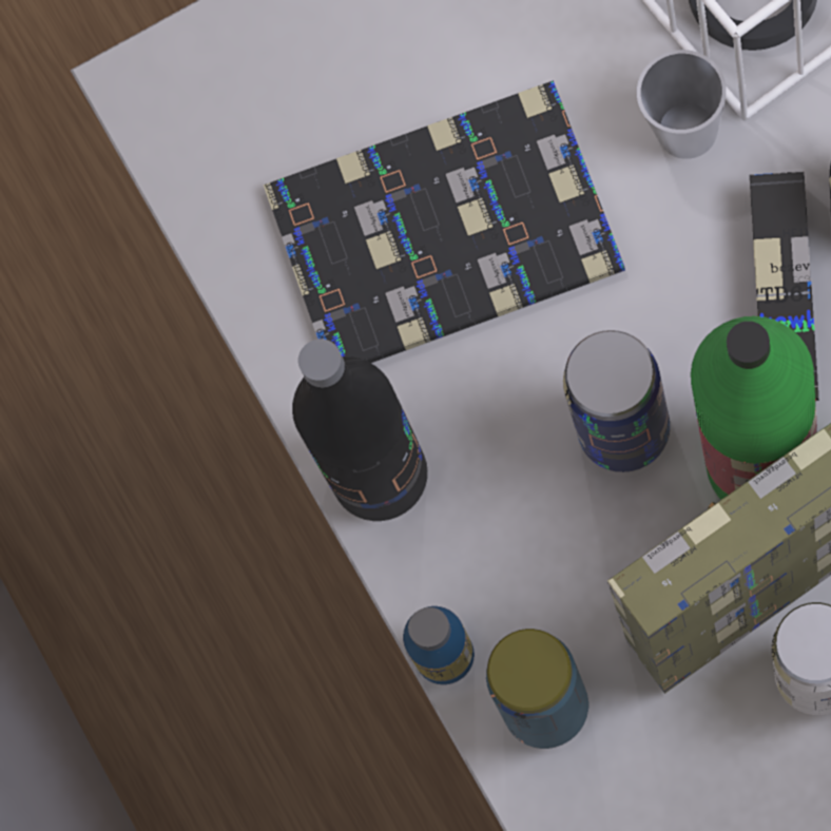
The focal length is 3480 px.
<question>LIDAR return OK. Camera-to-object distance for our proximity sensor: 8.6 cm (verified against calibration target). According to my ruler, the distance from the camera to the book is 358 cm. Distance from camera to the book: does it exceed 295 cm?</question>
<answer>Yes.</answer>
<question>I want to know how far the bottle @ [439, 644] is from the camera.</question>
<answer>The z-distance from the camera to the bottle @ [439, 644] is 335 cm.</answer>
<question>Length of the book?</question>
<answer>Along its longest axis, the book measures 32 cm.</answer>
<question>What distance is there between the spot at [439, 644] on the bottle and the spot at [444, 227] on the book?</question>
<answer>Taking depth into account, the spot at [439, 644] on the bottle and the spot at [444, 227] on the book are 48 cm apart.</answer>
